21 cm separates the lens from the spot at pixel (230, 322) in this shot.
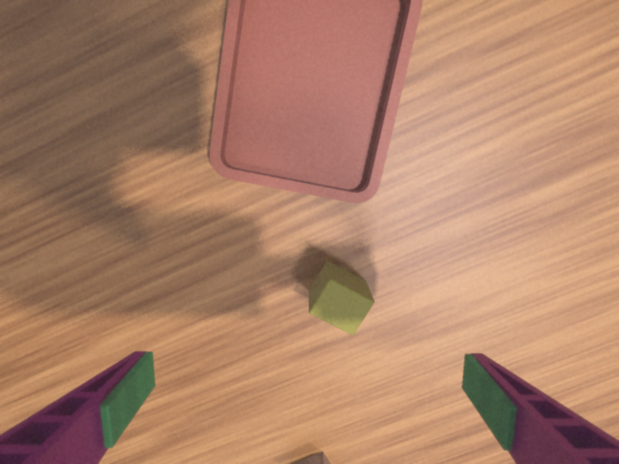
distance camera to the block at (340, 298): 17.6 cm
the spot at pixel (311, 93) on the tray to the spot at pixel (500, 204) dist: 11.3 cm
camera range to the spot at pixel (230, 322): 21 cm
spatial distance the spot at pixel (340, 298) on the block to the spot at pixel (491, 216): 9.3 cm
